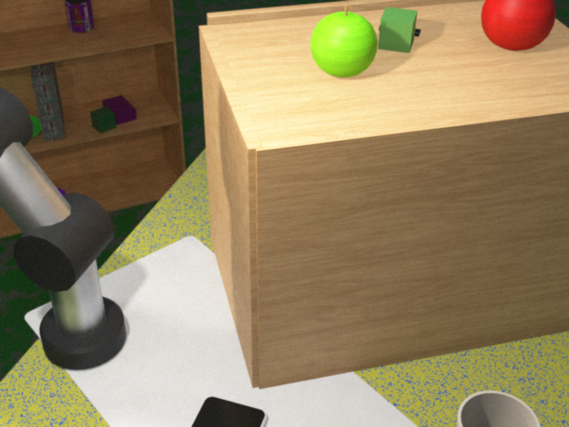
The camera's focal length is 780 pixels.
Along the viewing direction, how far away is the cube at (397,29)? 85.5 cm or so.
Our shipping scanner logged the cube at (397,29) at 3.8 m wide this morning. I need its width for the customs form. 3.8 m can't be right. It looks like about 3.8 cm.
